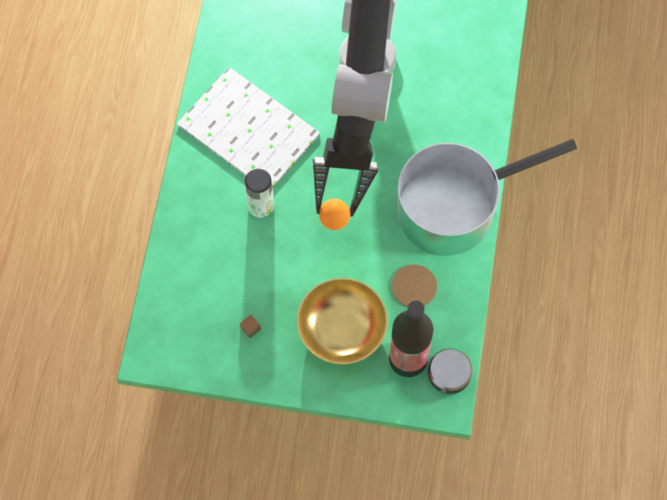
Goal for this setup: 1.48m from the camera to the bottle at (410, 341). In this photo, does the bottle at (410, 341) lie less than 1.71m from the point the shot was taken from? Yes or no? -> no
